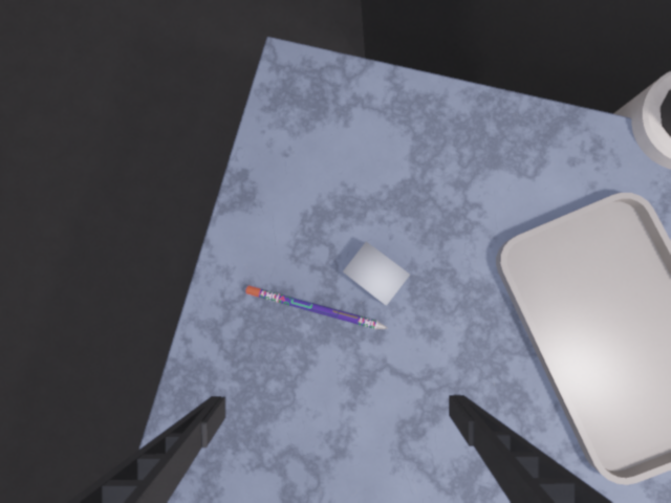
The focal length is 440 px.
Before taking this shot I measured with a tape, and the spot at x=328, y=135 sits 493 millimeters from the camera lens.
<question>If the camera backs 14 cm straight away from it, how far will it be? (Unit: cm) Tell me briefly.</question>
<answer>Going by the figure you gave, it's 63.3 cm.</answer>
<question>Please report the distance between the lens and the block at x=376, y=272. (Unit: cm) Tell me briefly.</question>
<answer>The camera is 45.1 cm from the block at x=376, y=272.</answer>
